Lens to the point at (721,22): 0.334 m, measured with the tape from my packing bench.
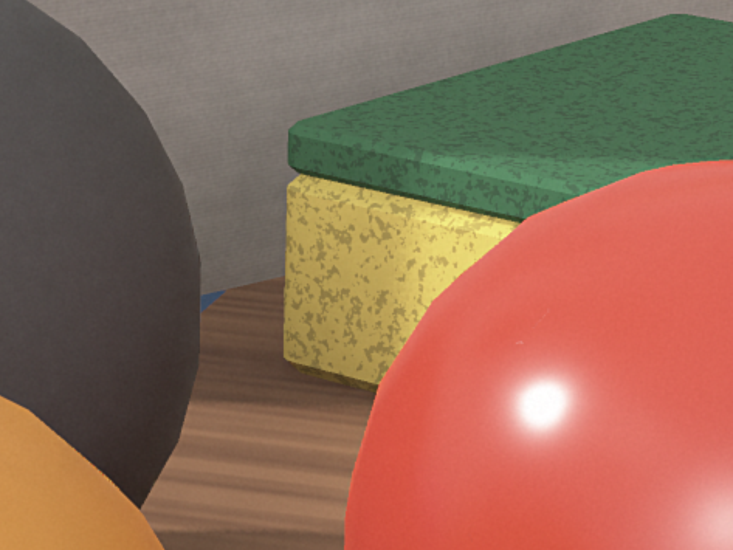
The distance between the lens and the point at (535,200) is 0.269 m.
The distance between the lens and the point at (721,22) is 0.334 m.
